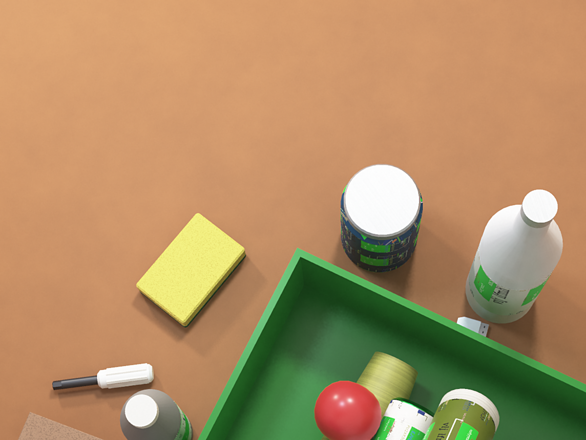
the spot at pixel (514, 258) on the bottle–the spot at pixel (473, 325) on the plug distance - 20.7 centimetres
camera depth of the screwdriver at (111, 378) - 136.4 centimetres
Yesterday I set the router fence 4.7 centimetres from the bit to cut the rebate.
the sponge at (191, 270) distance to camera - 138.9 centimetres
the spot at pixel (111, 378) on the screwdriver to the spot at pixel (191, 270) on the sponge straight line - 14.4 centimetres
